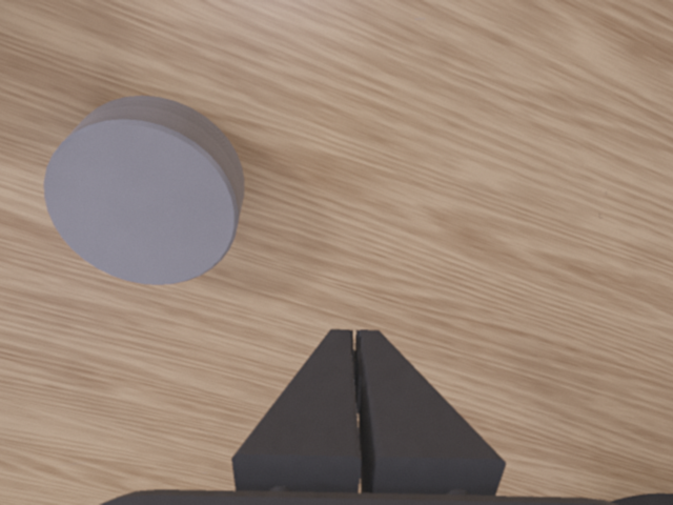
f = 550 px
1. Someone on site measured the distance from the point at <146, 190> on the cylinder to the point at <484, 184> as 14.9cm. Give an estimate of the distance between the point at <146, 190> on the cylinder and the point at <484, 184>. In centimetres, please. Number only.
14.9
